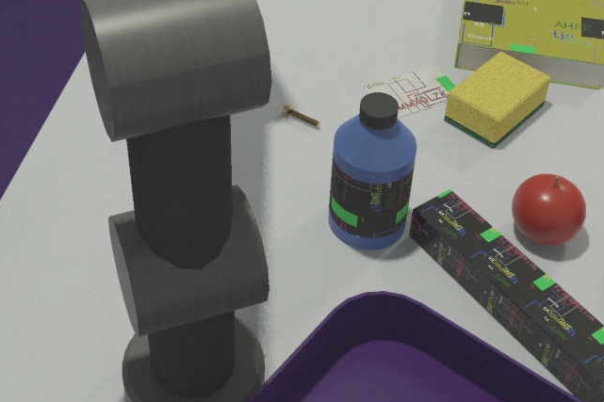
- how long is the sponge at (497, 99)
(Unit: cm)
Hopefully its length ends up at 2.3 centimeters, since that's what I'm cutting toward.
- 9.5 centimeters
